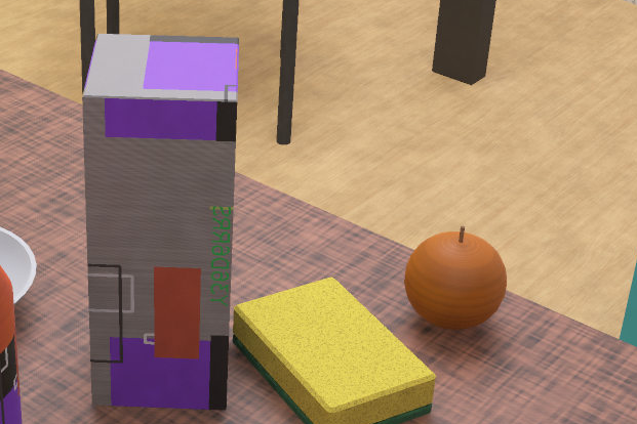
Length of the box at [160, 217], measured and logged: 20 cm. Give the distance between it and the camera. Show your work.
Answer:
Physical size ≈ 20.0 cm (given)
Endpoints: (149, 406), (162, 36)
Size in the image = √((162 - 149)² + (406 - 36)²) = 370 px
Focal length ≈ 1390 px
Depth = focal length × physical size / size in the image = 1390 × 20.0 / 370 = 75.1 cm
